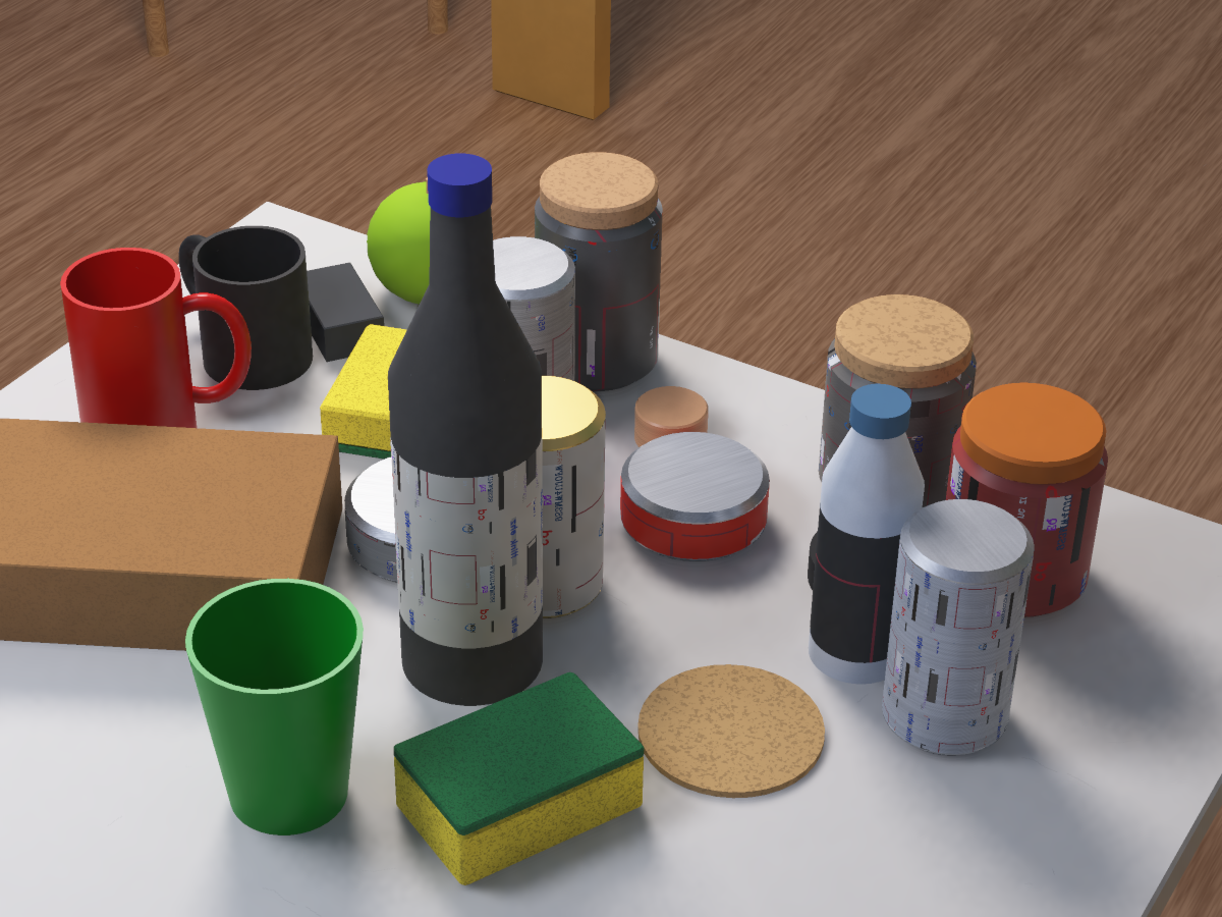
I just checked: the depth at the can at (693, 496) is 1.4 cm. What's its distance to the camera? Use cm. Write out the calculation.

1.4 cm can't be right, so I'll go by the picture.
True size ≈ 8.4 cm
Endpoints: (620, 496), (768, 496)
Apparent size = 768 - 620 = 148 px
Focal length ≈ 2430 px
Depth = focal length × true size / apparent size = 2430 × 8.4 / 148 = 137.9 cm
